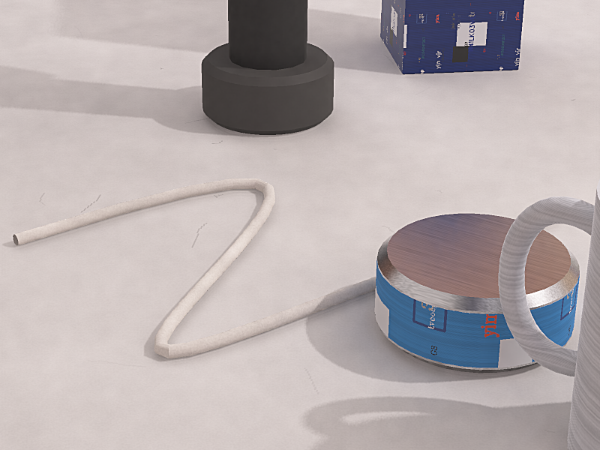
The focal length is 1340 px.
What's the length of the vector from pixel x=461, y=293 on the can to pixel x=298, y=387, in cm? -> 7.5 cm
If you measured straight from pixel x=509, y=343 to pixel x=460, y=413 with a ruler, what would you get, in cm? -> 3.7 cm
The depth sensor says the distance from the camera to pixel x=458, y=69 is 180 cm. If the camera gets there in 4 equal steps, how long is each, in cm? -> 45 cm
